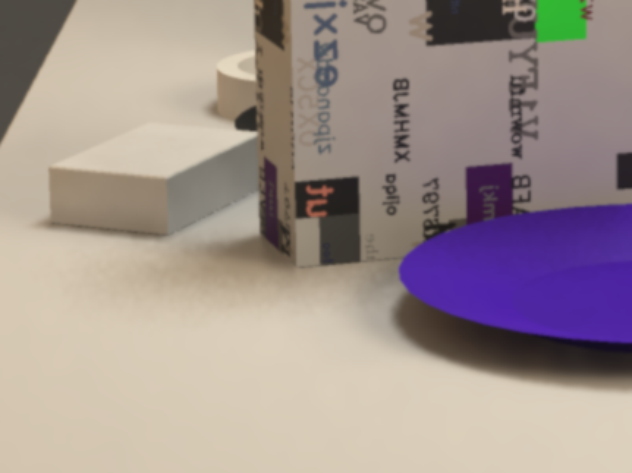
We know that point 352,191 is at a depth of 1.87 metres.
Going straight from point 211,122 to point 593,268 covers 0.45 metres.
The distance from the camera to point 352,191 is 1.87 metres.
